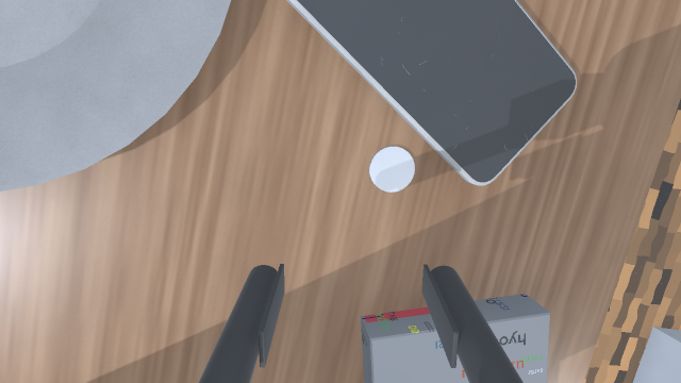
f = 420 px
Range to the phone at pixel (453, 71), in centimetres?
19.7 cm
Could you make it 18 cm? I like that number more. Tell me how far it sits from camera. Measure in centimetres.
19.7 cm
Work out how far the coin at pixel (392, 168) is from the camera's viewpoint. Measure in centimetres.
20.9 cm
